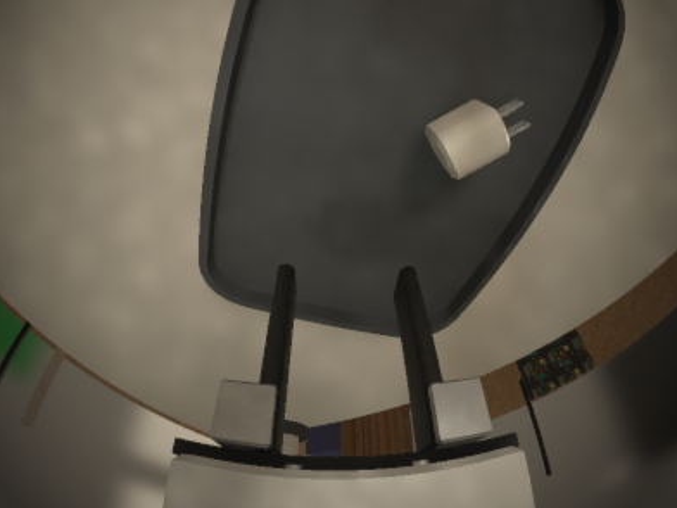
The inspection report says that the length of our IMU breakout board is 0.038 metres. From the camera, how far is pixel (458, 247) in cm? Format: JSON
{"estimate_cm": 20.4}
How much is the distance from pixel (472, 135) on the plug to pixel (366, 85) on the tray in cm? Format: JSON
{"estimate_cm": 5.9}
